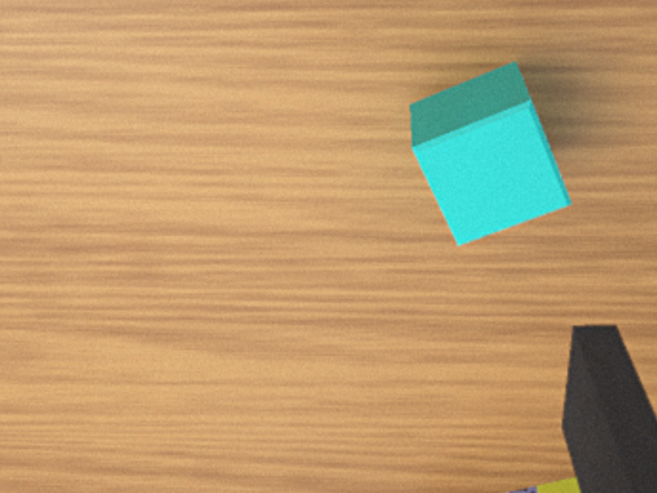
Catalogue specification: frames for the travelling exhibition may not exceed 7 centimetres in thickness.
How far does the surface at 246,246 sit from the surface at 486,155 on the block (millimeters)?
Roughly 73 mm in a straight line.

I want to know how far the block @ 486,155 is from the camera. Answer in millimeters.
175 mm, roughly.

